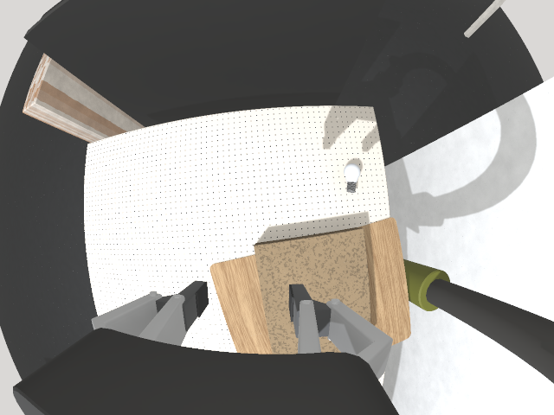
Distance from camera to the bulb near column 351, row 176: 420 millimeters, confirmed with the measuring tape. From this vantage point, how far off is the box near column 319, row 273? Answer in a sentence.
The camera depth at the box near column 319, row 273 is 390 millimeters.

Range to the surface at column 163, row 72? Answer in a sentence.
The surface at column 163, row 72 sits 490 millimeters from the camera.

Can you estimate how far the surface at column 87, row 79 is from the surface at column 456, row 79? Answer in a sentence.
Between the surface at column 456, row 79 and the surface at column 87, row 79, the distance is 2727 millimeters.

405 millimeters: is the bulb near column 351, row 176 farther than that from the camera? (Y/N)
Y

